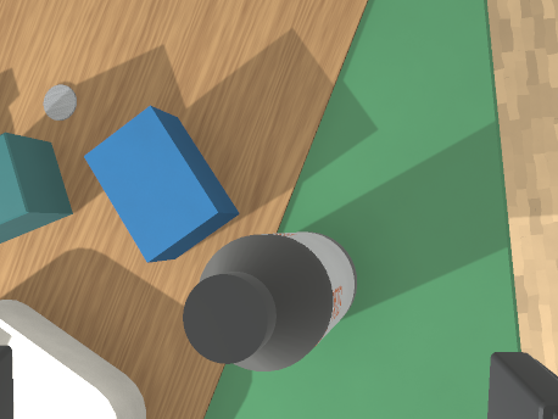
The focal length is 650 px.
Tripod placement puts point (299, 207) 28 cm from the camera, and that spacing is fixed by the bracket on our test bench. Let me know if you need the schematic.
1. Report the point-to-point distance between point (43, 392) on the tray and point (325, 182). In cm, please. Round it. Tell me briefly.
It comes to 16 cm.
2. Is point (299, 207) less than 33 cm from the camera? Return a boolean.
True
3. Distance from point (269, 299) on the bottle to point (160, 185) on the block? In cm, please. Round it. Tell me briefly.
I get 11 cm.
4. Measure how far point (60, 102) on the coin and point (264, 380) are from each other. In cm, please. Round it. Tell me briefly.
I get 16 cm.
